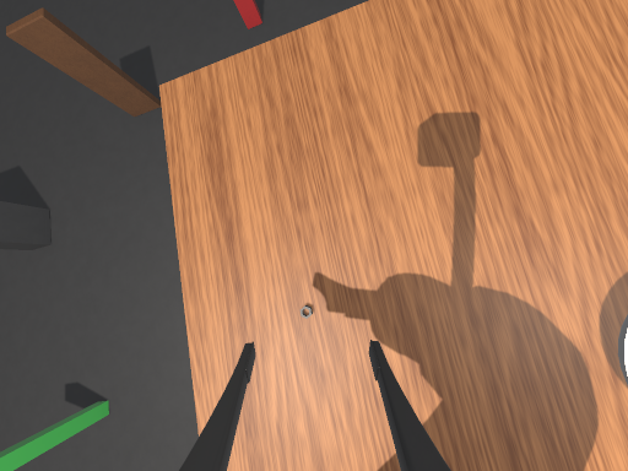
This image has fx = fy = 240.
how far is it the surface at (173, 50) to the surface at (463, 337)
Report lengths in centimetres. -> 183.8
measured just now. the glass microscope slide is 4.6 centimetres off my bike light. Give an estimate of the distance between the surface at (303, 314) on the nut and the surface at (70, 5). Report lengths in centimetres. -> 262.3
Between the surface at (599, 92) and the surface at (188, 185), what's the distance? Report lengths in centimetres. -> 36.9
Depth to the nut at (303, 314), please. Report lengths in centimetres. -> 21
